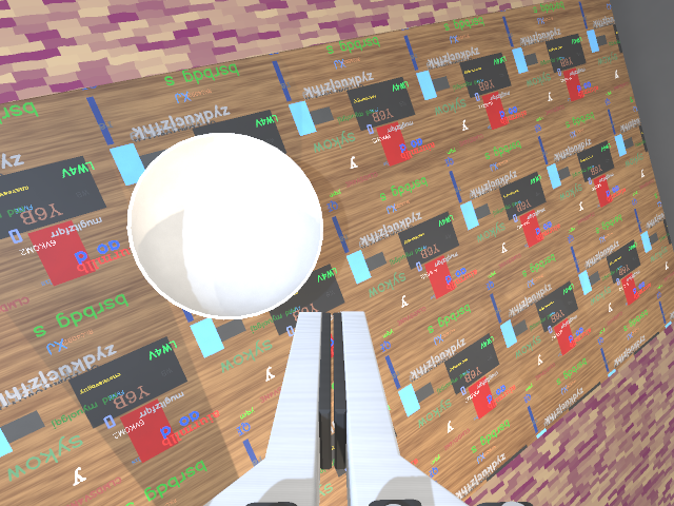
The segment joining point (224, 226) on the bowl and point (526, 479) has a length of 176.9 cm.
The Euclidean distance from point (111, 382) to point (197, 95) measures 33.8 cm.
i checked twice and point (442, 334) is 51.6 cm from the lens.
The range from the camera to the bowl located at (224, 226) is 40 cm.
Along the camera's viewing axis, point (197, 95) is 39.5 cm out.
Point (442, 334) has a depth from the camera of 51.6 cm.
